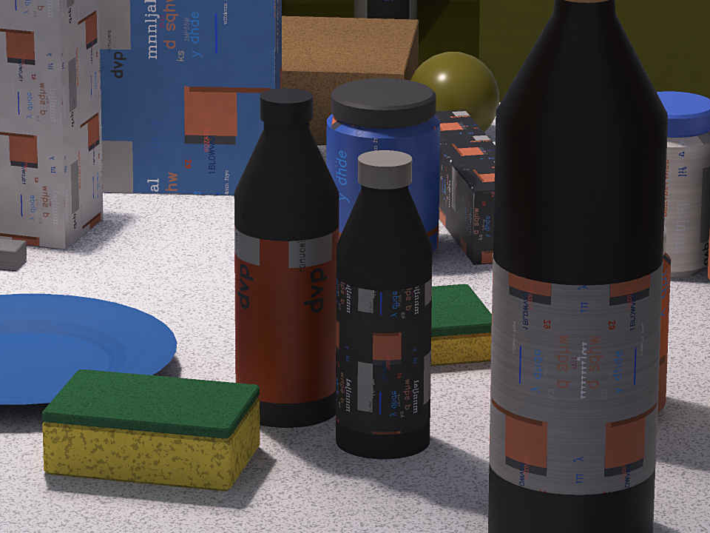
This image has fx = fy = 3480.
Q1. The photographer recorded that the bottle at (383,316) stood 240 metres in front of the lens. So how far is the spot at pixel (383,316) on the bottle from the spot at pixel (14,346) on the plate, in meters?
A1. 0.29 metres

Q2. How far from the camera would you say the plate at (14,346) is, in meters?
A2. It's about 2.11 metres away.

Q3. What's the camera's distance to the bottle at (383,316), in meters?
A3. 240 metres can't be right. It looks like about 1.93 metres.

